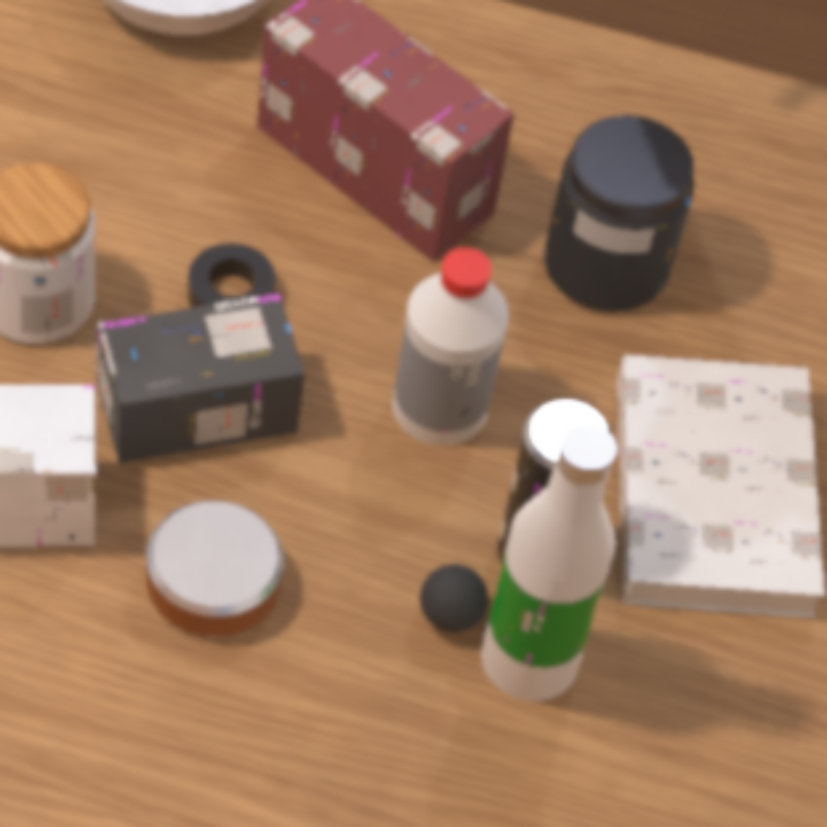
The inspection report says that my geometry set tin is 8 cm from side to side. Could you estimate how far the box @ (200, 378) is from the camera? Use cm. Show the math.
True size: about 8.8 cm
Edge pixels: (189, 310), (211, 444)
Size in pixels = sqrt((211 - 189)^2 + (444 - 310)^2) = 136 px
Focal length: about 2780 px
Distance from the camera = focal length * true size / size in pixels = 2780 * 8.8 / 136 = 179.9 cm
